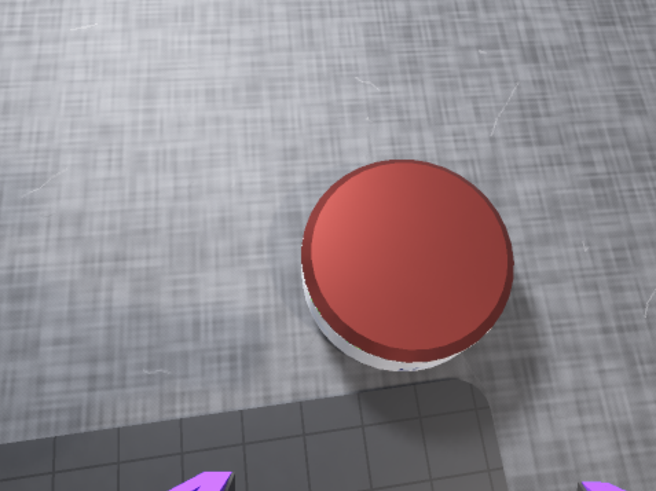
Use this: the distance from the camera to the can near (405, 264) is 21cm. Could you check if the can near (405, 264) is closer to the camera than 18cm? no
